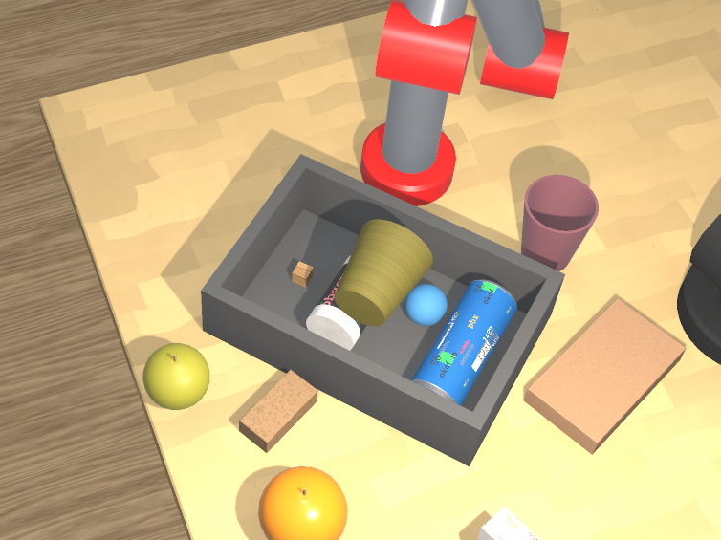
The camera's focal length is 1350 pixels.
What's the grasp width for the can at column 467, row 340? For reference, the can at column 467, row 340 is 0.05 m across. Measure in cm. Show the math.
Real size = 5.0 cm (your figure)
Answer: 5.0 cm
